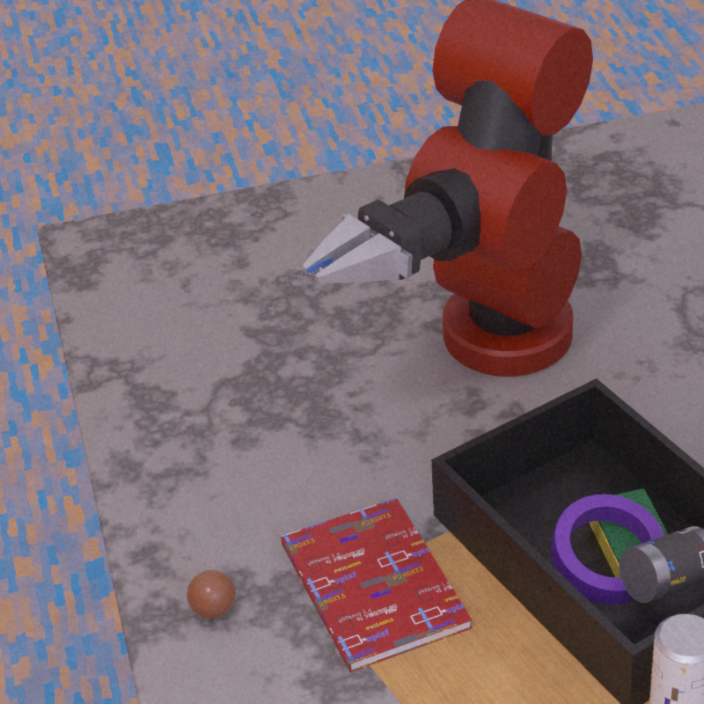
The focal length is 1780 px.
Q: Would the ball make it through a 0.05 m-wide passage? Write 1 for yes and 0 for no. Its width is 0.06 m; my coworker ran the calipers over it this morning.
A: 0.
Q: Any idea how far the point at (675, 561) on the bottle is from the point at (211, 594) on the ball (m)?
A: Straight line: 0.58 m.
